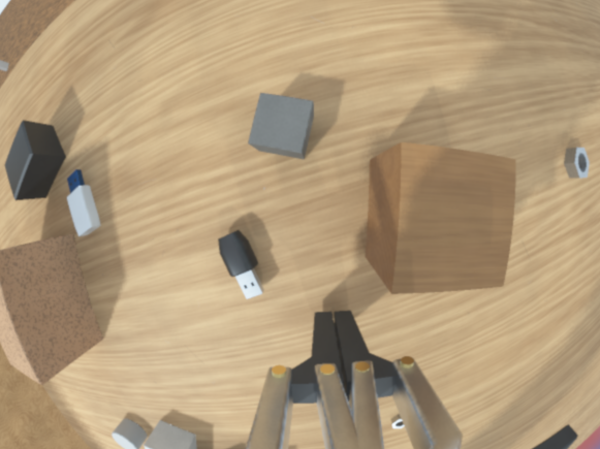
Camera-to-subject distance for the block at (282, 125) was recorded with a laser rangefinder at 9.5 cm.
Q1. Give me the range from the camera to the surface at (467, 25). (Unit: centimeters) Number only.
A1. 10

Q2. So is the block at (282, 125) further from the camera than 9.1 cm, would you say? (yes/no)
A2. Yes.

